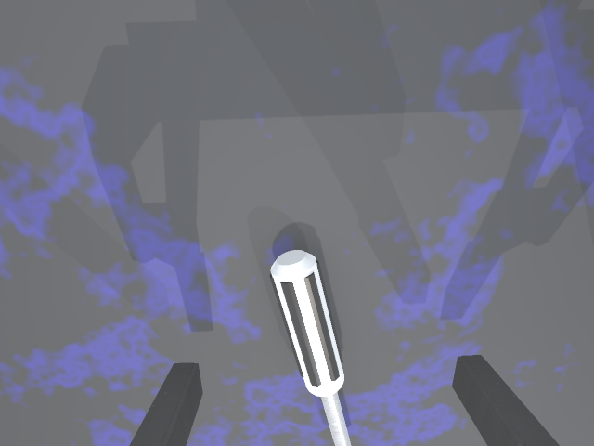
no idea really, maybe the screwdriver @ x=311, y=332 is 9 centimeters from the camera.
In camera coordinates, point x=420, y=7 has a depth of 9.3 centimeters.
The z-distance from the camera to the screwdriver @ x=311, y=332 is 11.2 centimeters.
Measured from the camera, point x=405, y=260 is 12.4 centimeters away.
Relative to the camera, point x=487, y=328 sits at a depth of 13.7 centimeters.
